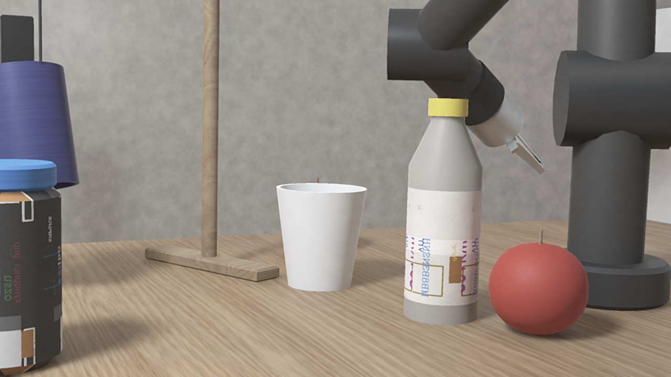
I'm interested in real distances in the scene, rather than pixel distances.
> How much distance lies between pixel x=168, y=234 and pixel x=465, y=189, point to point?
approximately 3311 mm
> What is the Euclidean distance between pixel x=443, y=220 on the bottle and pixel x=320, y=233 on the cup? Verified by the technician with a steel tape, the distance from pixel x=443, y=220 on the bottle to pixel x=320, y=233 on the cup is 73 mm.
73 mm
